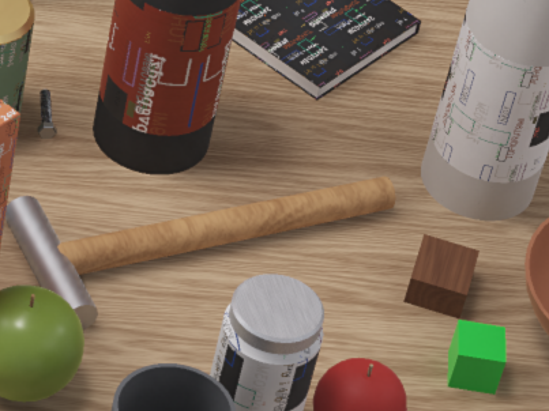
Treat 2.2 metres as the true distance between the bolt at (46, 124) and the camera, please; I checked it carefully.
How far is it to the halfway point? 1.1 metres
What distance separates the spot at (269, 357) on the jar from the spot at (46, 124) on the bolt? roughly 0.38 metres
